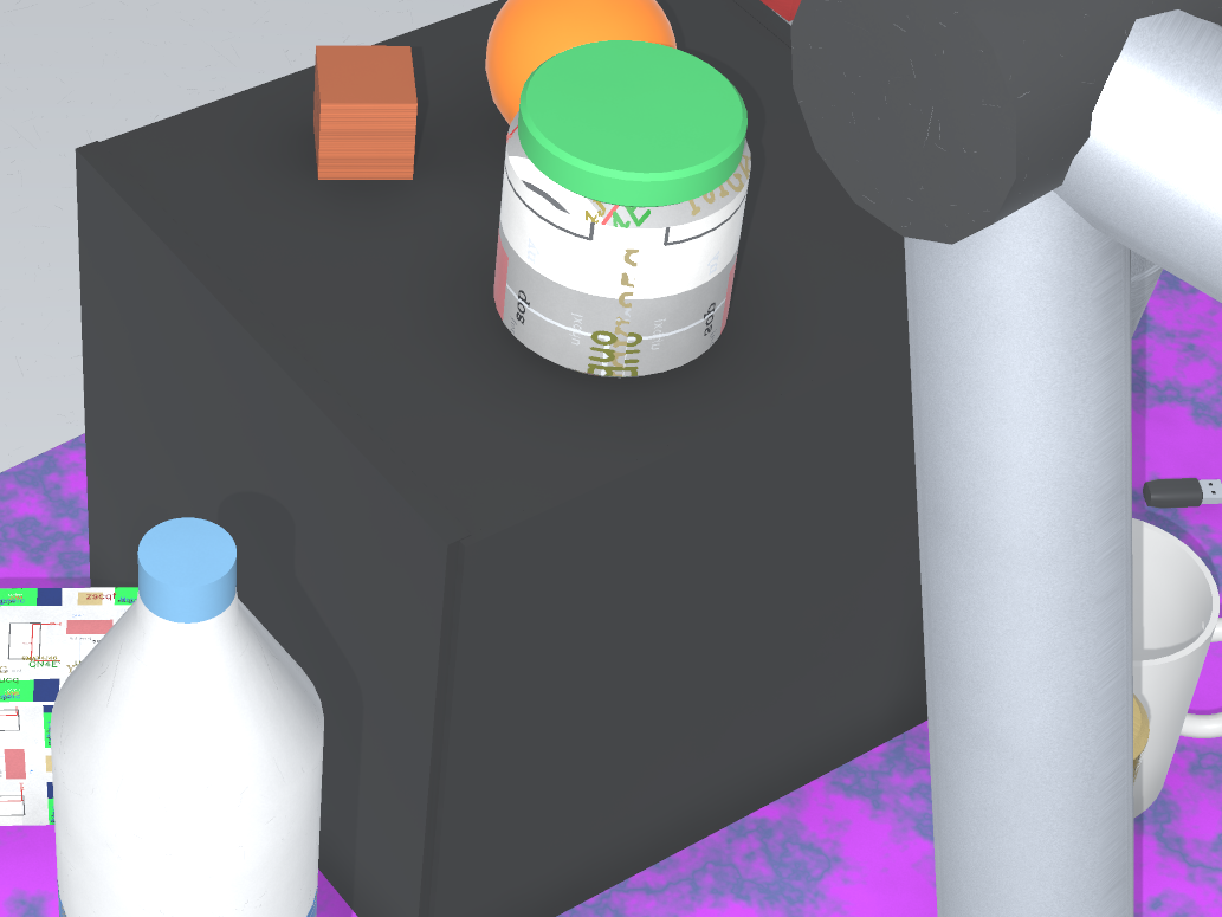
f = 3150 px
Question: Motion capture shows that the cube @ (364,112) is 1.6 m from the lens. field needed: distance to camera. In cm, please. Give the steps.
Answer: Distance from the camera ≈ 160.0 cm (your figure)
Answer: 160.0 cm
